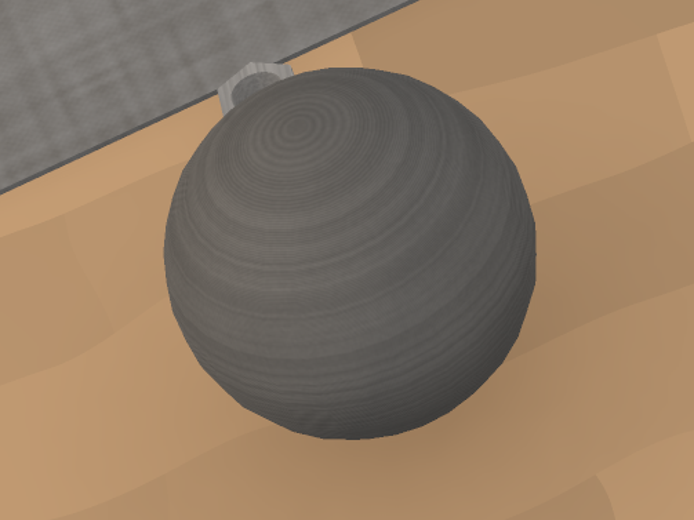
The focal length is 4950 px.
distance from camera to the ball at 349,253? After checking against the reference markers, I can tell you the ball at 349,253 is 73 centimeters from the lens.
73 centimeters
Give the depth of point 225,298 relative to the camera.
approx. 74 centimeters
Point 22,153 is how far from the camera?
approx. 84 centimeters
